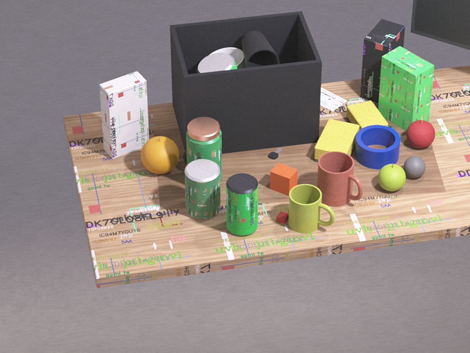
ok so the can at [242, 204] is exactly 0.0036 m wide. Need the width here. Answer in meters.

I think there's been a mix-up: it looks like 0.07 m, not 0.0036 m.

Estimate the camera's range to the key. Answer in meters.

approx. 3.51 m

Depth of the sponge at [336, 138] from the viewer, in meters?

approx. 3.49 m

